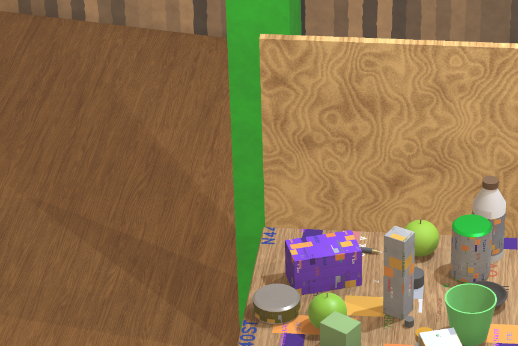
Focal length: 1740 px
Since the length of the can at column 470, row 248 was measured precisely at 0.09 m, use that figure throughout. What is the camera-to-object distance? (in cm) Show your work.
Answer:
Actual span ≈ 9.0 cm (your figure)
Opposite edges: (469, 283), (472, 214)
Span in pixels = √((472 − 469)² + (283 − 214)²) = 69 px
Depth = focal length × actual span / span in pixels = 1740 × 9.0 / 69 = 227.0 cm
